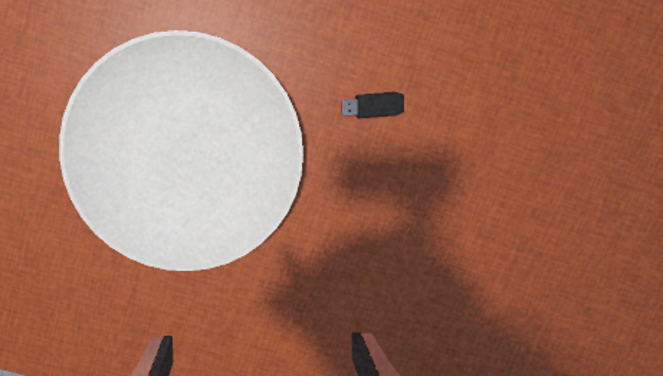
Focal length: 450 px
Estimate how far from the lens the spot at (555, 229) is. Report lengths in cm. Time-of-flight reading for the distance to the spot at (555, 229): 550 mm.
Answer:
55 cm
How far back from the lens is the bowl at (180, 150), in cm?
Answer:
44.6 cm
